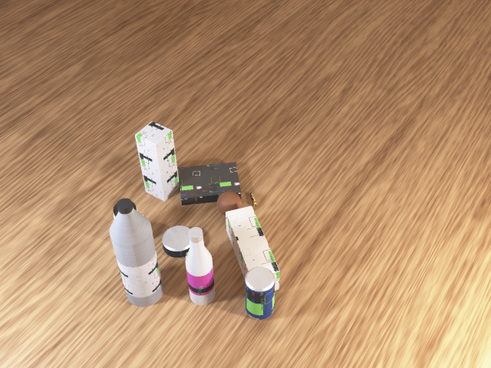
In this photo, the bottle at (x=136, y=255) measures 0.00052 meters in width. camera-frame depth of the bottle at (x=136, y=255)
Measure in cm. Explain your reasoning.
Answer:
0.00052 meters can't be right, so I'll go by the picture.
Physical size ≈ 8.4 cm
Edges: (115, 256), (155, 248)
Size in pixels = √((155 − 115)² + (256 − 248)²) = 41 px
Focal length ≈ 570 px
Distance from the camera = focal length × physical size ÷ size in pixels = 570 × 8.4 ÷ 41 = 116.8 cm
